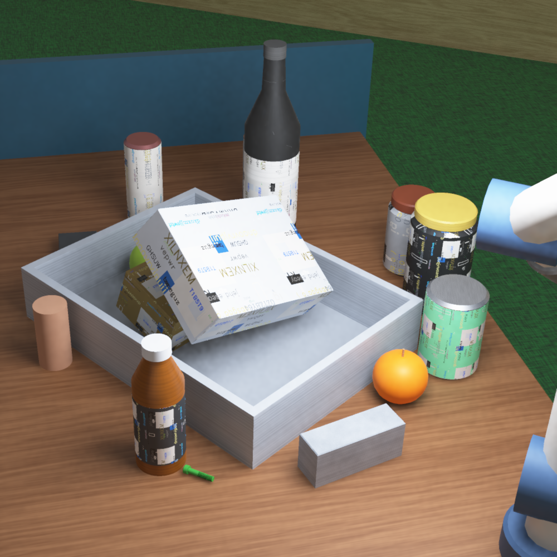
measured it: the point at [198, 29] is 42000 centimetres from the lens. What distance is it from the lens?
That 42000 centimetres doesn't fit this picture. I'd estimate 406.6 centimetres.
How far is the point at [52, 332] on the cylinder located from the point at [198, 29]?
305.5 centimetres.
